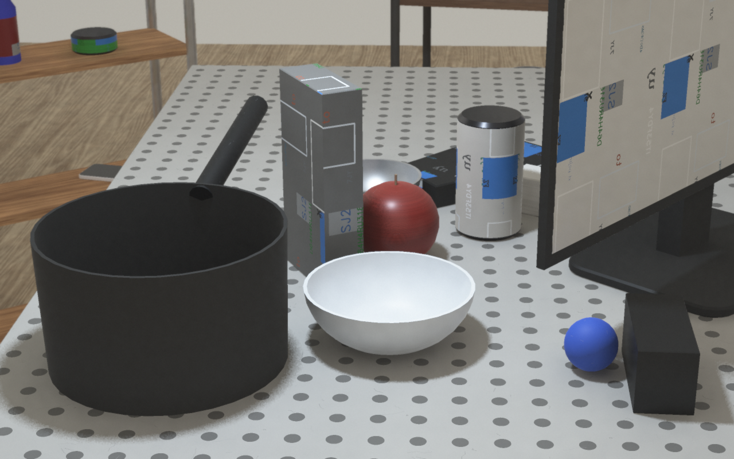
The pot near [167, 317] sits 0.954 m from the camera.
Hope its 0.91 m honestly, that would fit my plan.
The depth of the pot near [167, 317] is 0.954 m.
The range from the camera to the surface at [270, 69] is 1.901 m.
